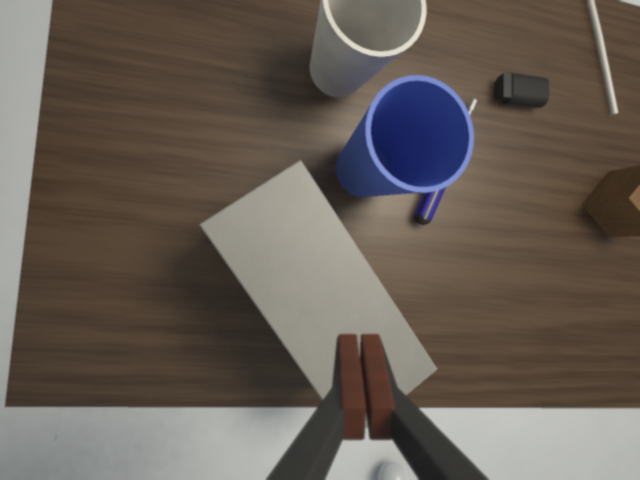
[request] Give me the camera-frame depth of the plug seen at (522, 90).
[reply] 34.1cm.
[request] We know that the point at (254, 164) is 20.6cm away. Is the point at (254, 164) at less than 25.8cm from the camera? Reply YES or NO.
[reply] YES.
